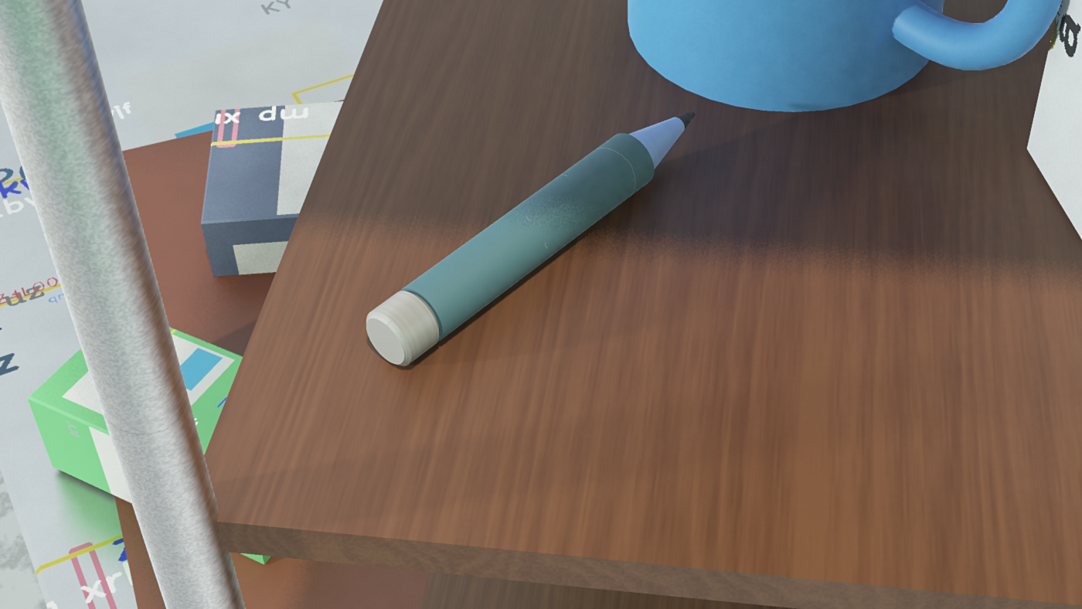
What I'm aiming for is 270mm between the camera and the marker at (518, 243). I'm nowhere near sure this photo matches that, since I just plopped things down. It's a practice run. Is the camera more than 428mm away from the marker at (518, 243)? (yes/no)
No
